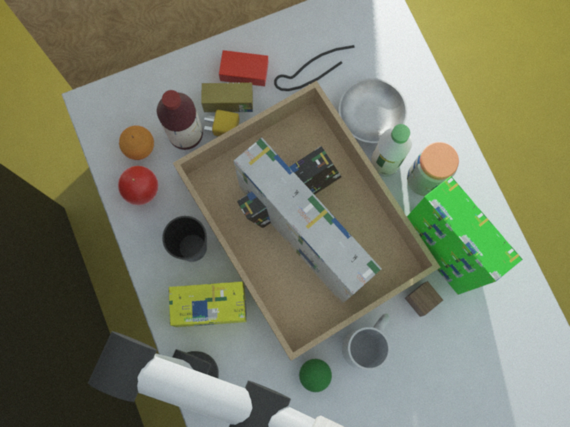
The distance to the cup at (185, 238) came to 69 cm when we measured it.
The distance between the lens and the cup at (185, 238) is 69 cm.
